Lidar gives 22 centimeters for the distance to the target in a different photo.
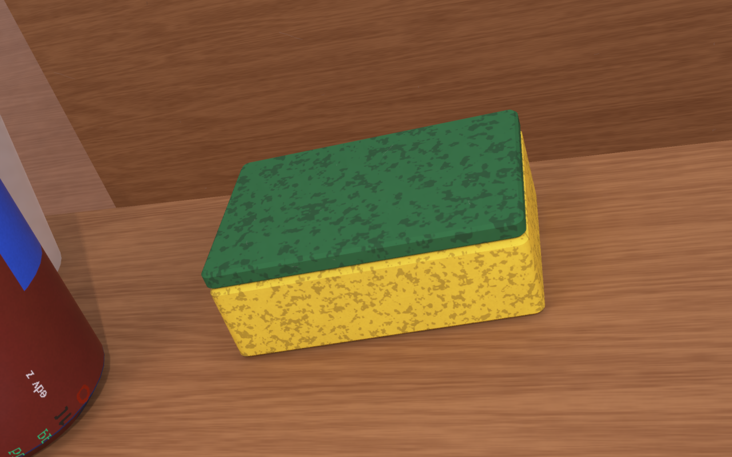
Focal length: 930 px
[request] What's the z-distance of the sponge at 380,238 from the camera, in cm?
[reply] 25.7 cm or so.
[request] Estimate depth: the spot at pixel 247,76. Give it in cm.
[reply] 64.7 cm.
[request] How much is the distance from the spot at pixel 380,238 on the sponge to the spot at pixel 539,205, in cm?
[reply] ~7.4 cm
